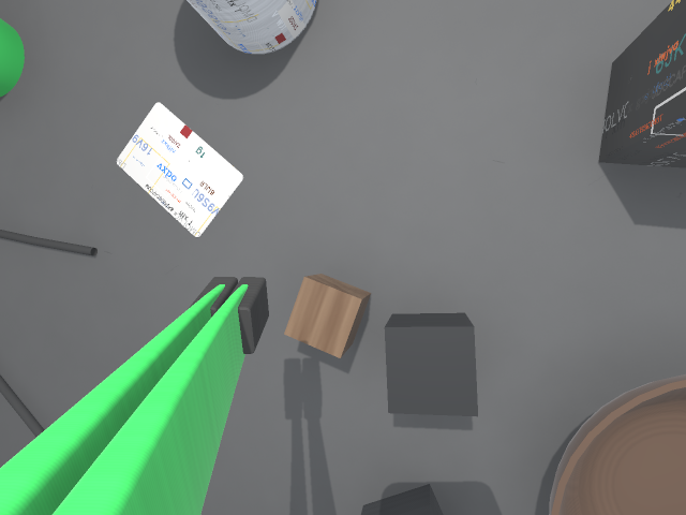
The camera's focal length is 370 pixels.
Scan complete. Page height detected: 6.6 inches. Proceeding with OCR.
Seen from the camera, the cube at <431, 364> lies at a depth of 7.2 inches.
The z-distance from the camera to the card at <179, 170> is 10.2 inches.
